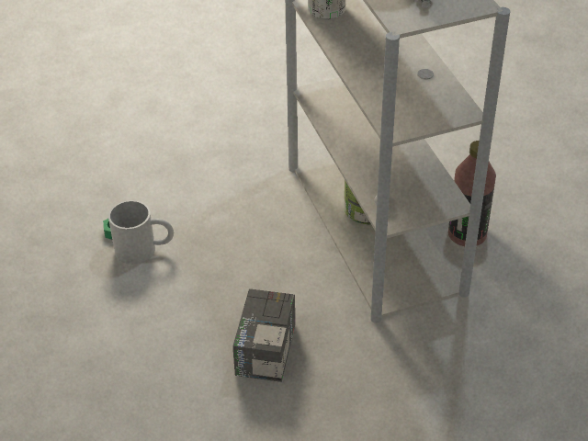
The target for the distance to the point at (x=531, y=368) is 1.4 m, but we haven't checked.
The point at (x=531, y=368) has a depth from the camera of 1.7 m.
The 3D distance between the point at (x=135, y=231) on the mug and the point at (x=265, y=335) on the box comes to 0.3 m.
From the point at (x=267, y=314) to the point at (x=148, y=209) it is 0.3 m.
